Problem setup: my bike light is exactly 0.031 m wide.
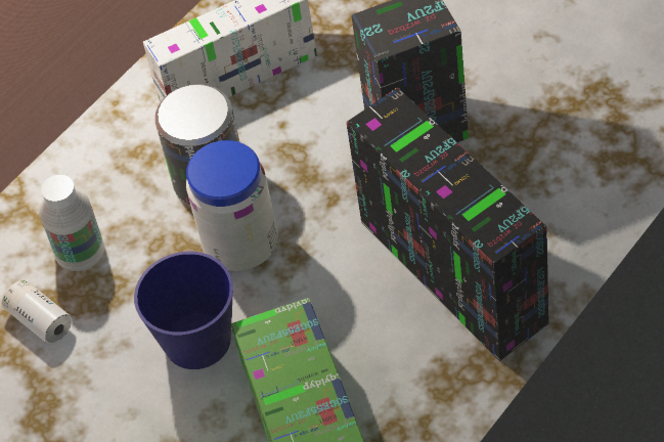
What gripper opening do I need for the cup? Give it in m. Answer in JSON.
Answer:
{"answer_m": 0.09}
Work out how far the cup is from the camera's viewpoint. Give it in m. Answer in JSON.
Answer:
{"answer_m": 1.82}
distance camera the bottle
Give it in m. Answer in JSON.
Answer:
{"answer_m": 1.8}
